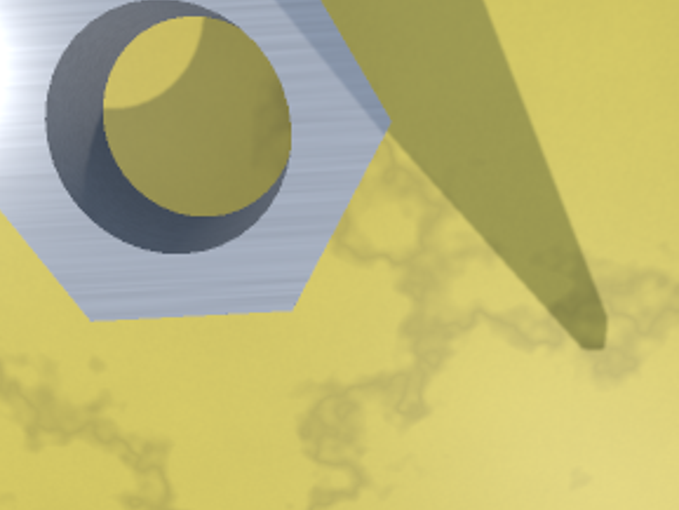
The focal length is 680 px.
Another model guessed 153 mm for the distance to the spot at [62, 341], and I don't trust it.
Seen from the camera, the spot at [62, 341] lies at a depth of 95 mm.
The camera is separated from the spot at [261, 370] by 98 mm.
